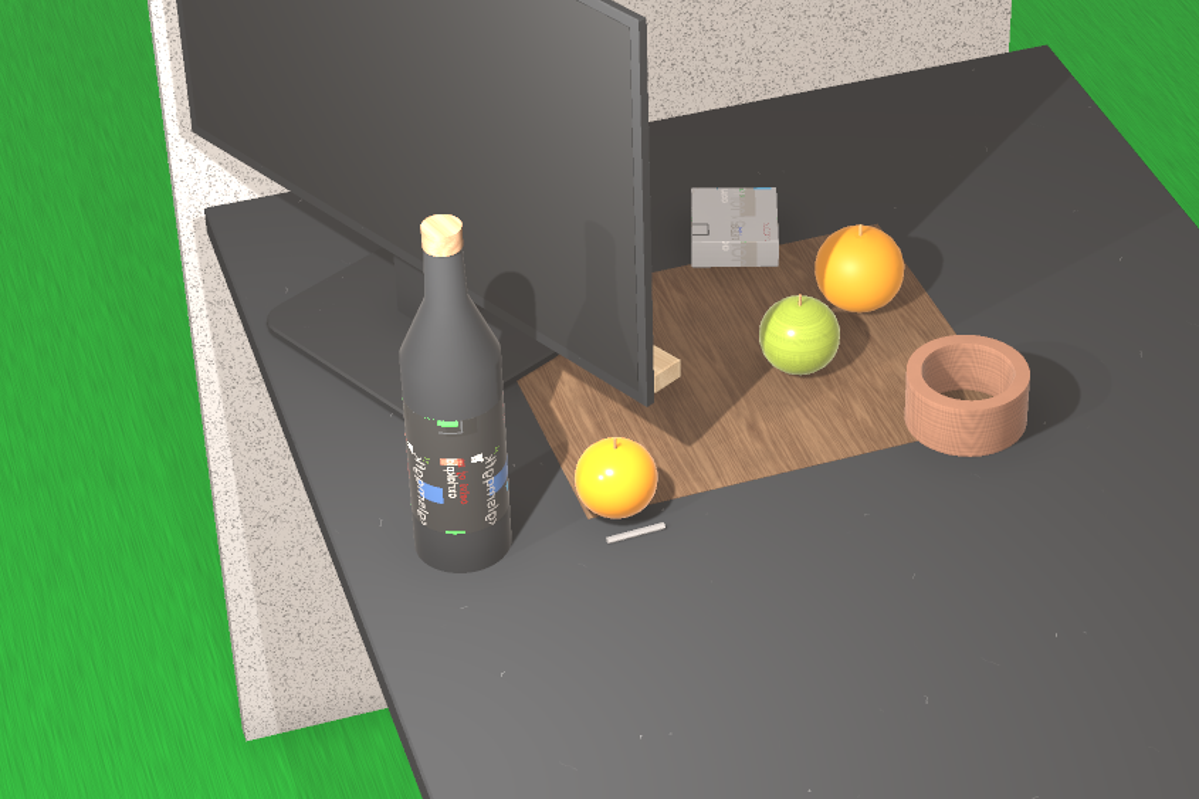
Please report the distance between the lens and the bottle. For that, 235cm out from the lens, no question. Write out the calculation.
Distance from the camera ≈ 235.0 cm (your figure)
So the depth is 235.0 cm.
